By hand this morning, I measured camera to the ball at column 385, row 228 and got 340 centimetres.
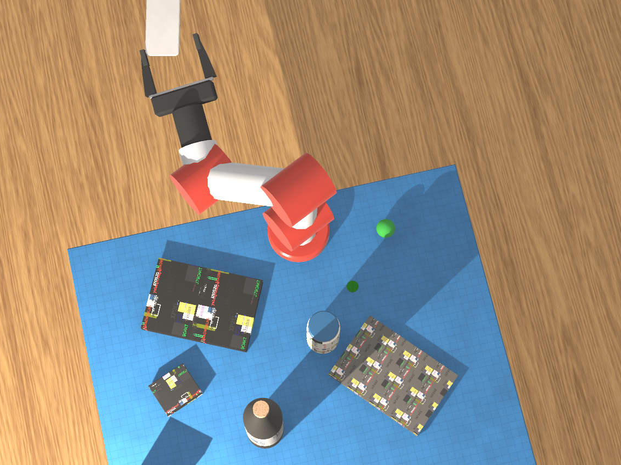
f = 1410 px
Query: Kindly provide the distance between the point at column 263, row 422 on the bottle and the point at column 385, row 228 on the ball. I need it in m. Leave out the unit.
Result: 0.61
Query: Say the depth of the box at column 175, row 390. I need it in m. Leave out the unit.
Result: 3.31
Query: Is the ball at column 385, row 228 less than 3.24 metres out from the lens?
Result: no
